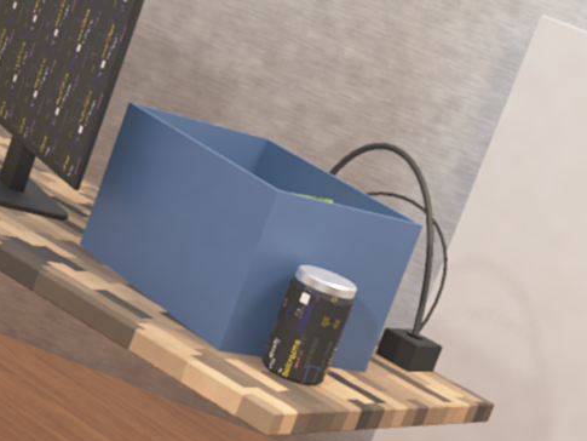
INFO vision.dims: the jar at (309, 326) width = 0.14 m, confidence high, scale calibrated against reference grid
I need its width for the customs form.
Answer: 0.14 m
